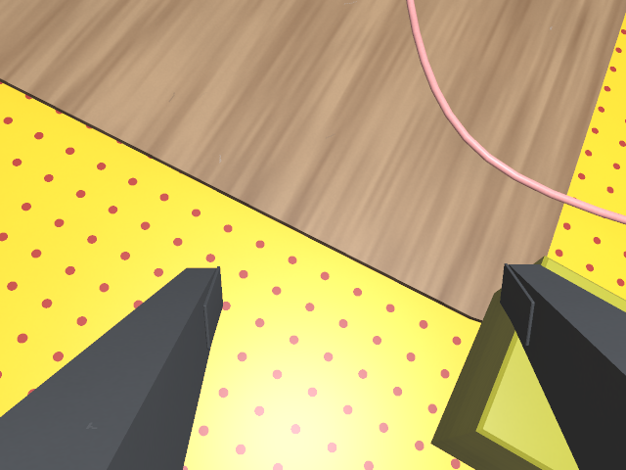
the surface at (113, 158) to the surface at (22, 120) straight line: 3.3 cm.
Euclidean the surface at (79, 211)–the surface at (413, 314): 11.2 cm.
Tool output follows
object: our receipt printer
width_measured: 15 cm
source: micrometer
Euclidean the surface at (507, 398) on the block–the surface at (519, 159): 10.6 cm.
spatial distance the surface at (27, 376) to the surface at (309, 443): 8.2 cm.
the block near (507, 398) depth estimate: 14.9 cm.
